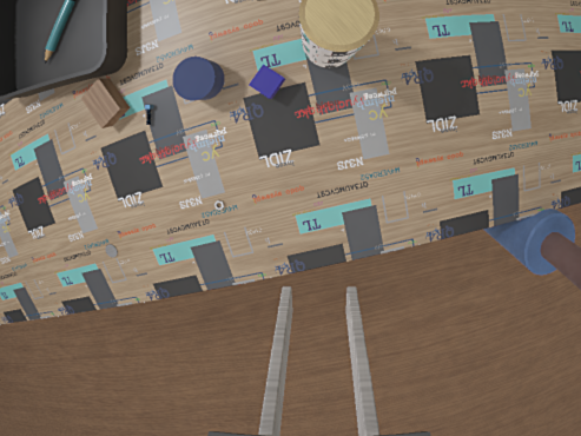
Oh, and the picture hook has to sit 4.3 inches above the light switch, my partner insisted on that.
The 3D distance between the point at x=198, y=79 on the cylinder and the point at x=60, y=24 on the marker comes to 8.3 inches.
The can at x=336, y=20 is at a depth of 7.8 inches.
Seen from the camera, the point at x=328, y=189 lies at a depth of 14.7 inches.
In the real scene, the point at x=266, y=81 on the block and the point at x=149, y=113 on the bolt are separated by 5.4 inches, point to point.
